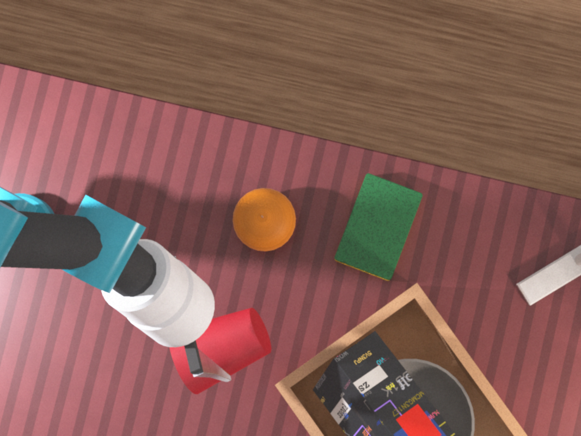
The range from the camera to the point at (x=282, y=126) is 2.32 meters.
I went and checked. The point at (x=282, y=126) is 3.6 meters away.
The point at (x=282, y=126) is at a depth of 3.6 meters.
